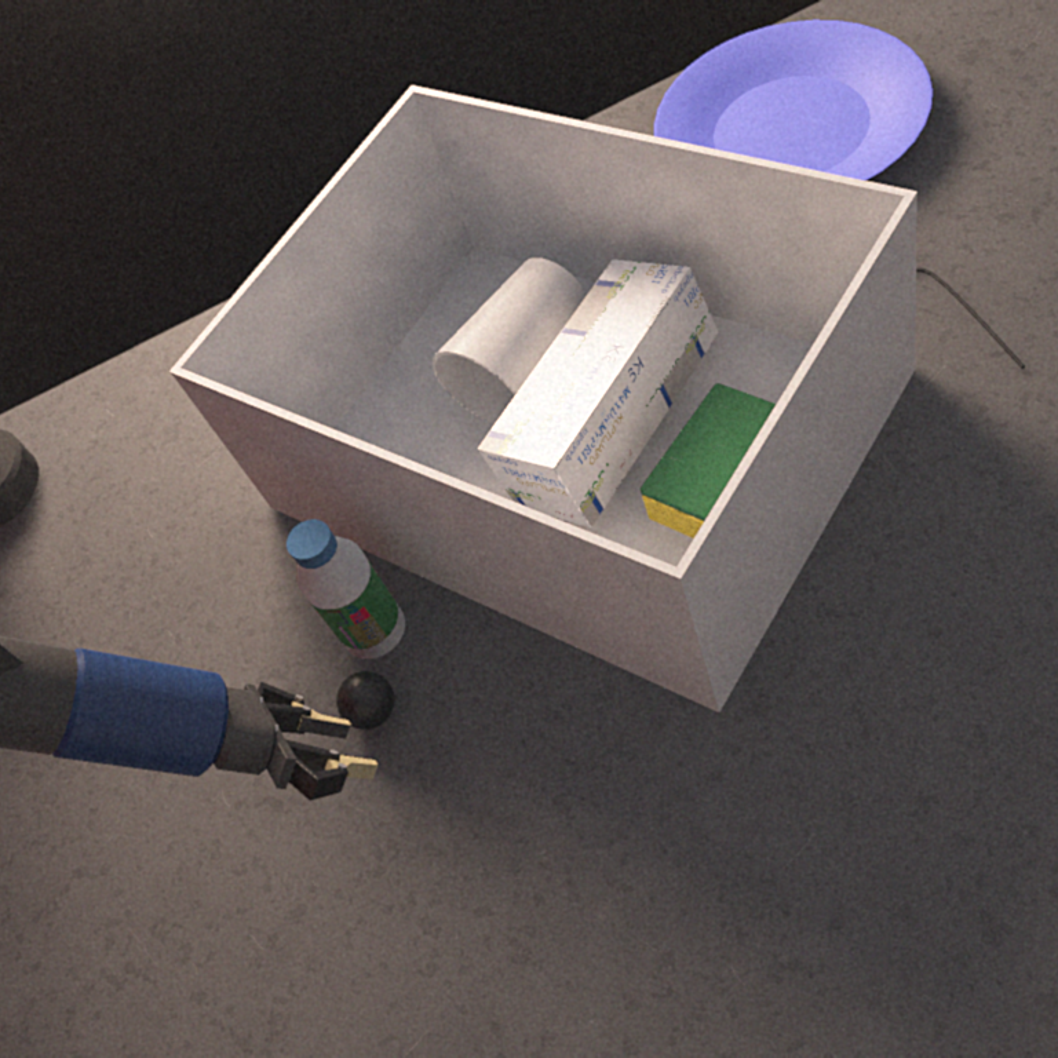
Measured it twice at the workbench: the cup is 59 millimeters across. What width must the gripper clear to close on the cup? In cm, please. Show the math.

Actual size = 5.9 cm (as stated)
No estimate is needed, so the answer is 5.9 cm.
